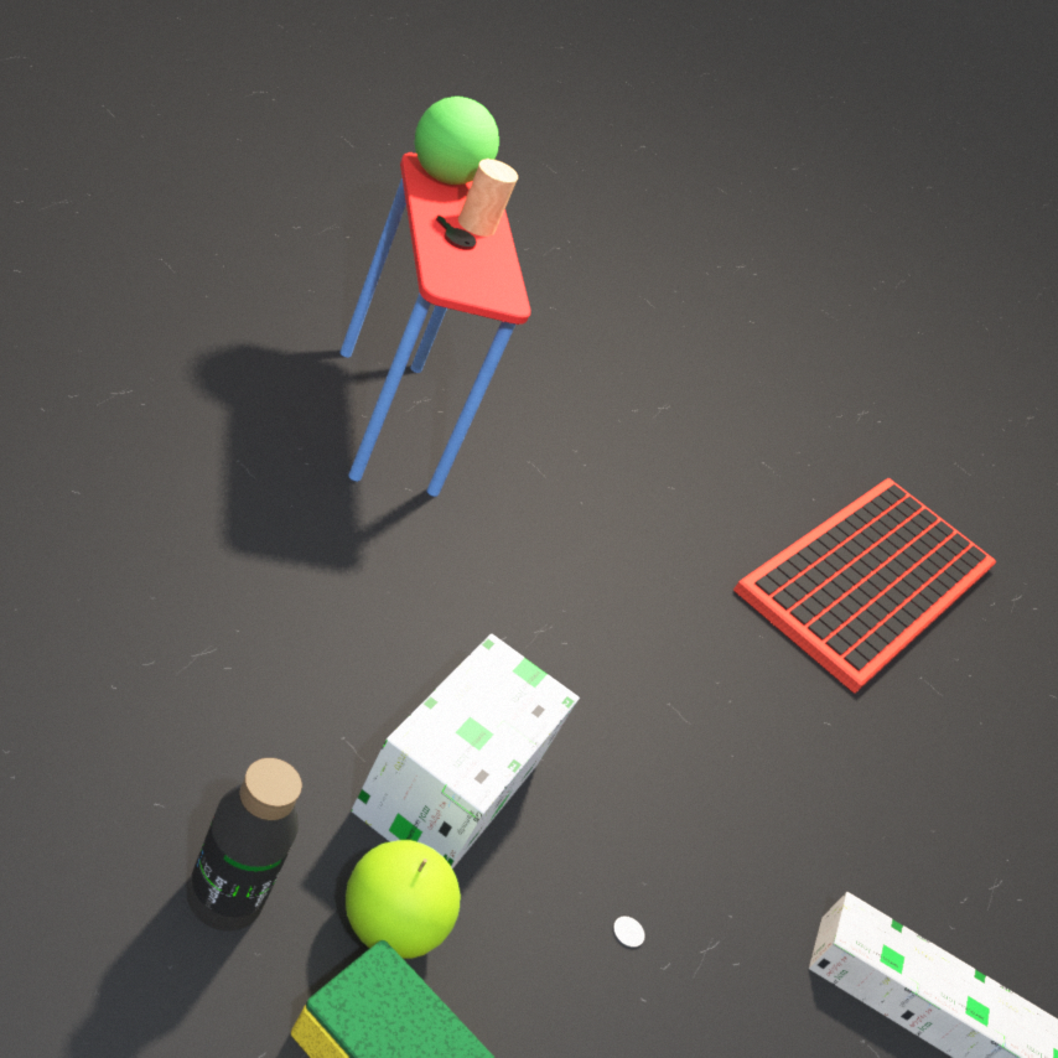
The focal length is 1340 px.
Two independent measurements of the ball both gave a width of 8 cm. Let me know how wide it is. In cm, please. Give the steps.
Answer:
True span ≈ 8.0 cm (your figure)
There's nothing to calculate: the width is 8.0 cm.
